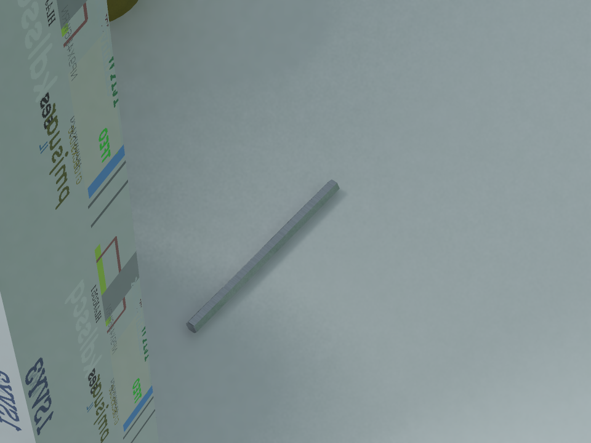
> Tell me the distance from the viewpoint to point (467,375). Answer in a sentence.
I'd say 59.9 centimeters.
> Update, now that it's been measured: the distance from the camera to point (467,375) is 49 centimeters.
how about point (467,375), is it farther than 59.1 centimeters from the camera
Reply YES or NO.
NO.
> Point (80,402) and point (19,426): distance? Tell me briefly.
Straight line: 2 centimeters.
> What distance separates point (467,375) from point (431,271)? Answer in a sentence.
It comes to 3.8 centimeters.
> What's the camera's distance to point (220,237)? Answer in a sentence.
The camera is 51.9 centimeters from point (220,237).
